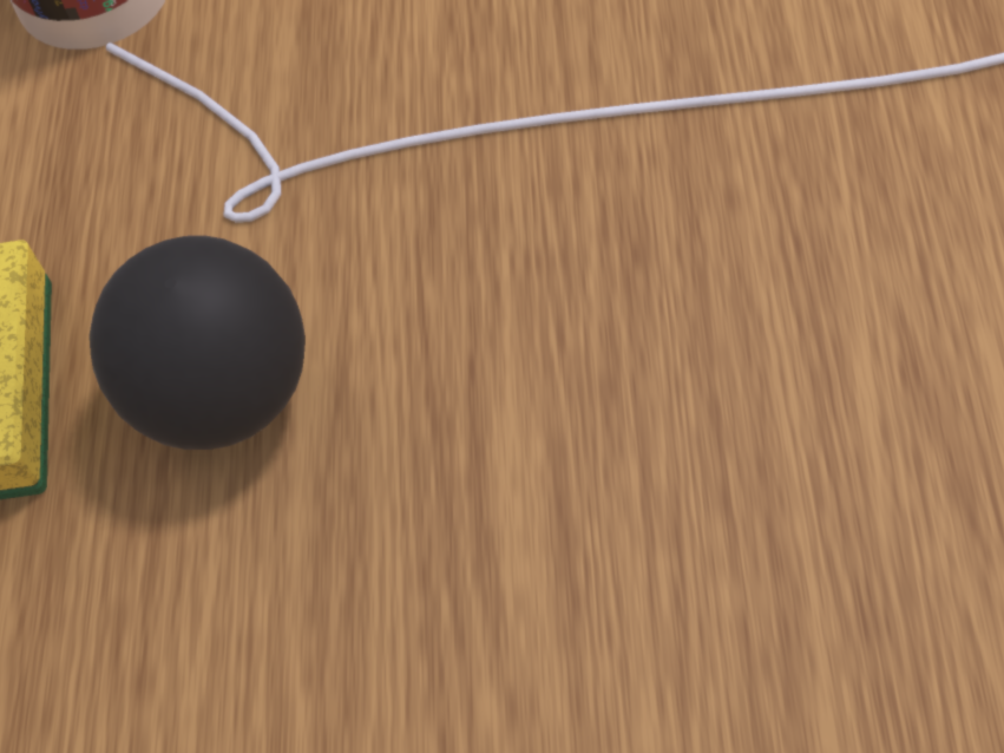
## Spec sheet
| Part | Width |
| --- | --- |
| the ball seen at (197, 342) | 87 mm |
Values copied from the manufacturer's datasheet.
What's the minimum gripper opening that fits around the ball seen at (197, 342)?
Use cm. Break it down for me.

Physical size: about 8.7 cm (as stated)
No estimate is needed, so the answer is 8.7 cm.
